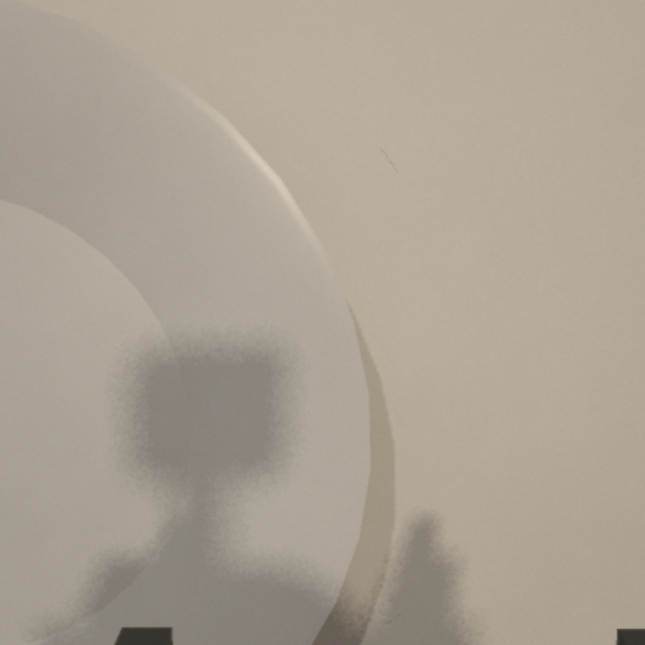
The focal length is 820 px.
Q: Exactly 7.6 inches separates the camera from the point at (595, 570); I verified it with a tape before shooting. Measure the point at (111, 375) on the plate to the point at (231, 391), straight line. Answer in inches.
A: 1 inch
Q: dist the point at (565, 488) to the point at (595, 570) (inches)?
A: 0.9 inches
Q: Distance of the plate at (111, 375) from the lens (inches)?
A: 7 inches
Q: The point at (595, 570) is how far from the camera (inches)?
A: 7.6 inches
